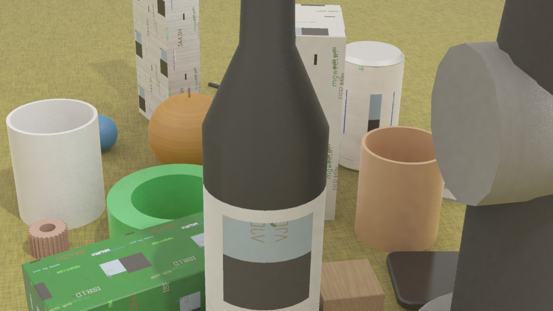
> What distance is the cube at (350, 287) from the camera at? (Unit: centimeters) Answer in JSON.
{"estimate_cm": 56.5}
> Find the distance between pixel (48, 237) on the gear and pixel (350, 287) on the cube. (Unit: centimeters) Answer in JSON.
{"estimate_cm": 25.8}
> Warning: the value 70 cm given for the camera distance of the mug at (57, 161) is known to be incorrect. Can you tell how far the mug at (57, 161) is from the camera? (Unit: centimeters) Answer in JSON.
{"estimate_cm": 67.4}
